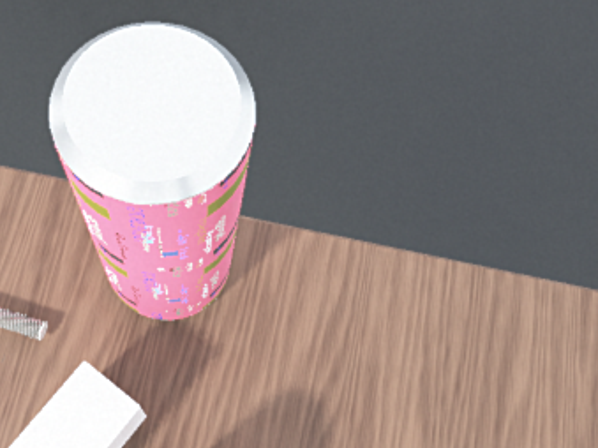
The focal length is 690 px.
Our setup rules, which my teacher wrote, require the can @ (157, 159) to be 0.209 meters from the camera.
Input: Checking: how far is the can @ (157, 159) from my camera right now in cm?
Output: about 16.8 centimeters
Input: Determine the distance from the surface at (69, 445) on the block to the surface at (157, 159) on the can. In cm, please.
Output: about 12 centimeters
